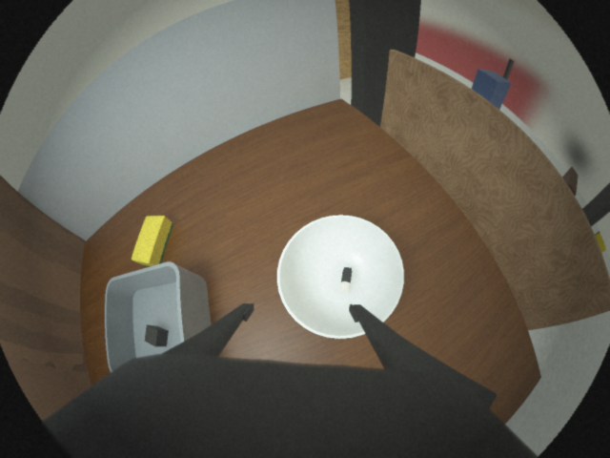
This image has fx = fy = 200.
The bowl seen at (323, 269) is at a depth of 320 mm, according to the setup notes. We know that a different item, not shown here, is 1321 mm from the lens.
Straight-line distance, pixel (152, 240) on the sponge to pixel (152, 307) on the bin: 143 mm.
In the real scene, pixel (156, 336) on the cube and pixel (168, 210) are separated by 306 mm, point to point.
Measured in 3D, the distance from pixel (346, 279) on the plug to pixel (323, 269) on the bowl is 42 mm.
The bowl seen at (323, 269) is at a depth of 320 mm.
